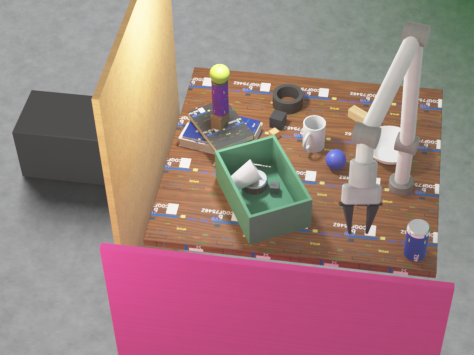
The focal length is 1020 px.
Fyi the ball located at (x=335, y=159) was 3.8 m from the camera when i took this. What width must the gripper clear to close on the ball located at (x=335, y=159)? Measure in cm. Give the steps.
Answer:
Distance ≈ 380.0 cm (from the question)
Edges: (325, 159), (346, 159)
Size in the image = 346 - 325 = 21 px
True size = distance · size in the image / focal length = 380.0 · 21 / 1020 = 7.8 cm
